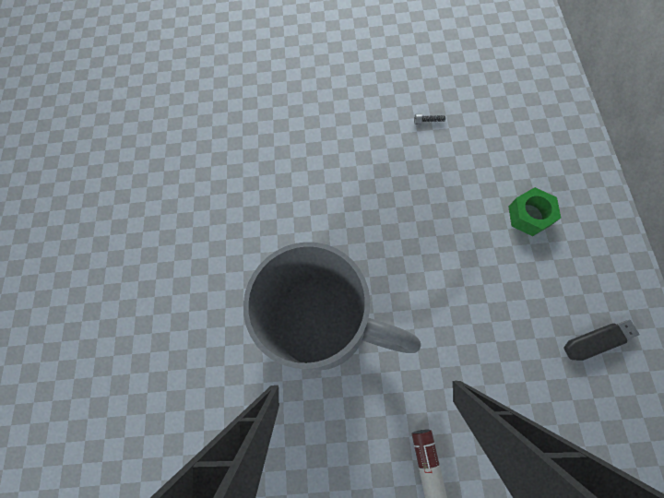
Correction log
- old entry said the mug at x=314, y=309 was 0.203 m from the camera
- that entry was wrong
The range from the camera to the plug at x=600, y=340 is 0.269 m.
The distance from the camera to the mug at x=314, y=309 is 0.294 m.
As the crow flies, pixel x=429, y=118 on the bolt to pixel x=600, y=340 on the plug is 0.227 m.
